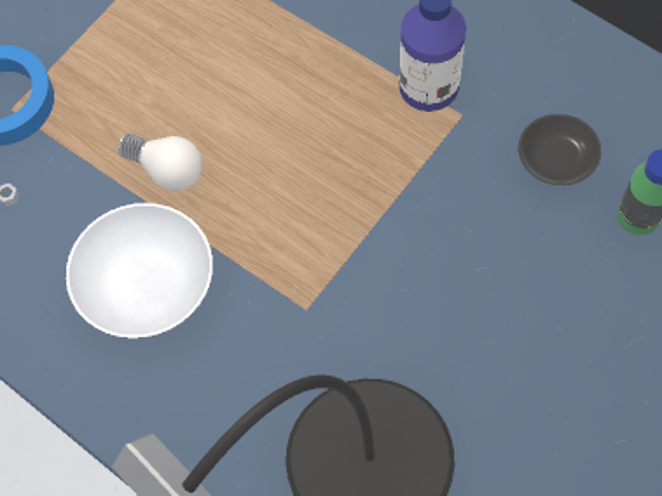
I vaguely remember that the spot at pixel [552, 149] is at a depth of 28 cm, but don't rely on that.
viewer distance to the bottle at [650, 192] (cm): 102.1
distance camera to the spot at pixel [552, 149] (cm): 113
